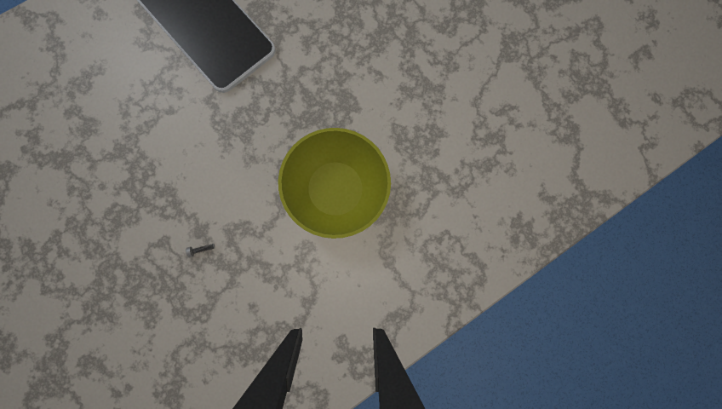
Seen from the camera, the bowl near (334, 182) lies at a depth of 379mm.
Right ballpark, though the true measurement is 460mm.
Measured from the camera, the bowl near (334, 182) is 460mm away.
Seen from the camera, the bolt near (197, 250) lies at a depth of 438mm.
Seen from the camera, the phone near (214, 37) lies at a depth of 473mm.
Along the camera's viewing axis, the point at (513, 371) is 1162mm out.
